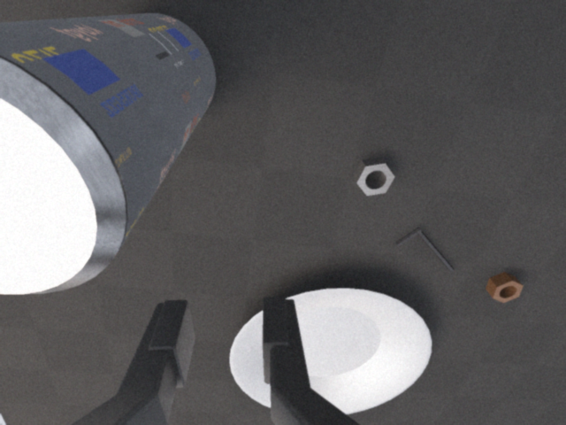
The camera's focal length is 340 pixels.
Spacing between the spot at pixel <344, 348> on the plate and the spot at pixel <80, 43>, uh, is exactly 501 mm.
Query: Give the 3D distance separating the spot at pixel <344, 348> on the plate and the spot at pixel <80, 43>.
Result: 501 mm, as you mentioned.
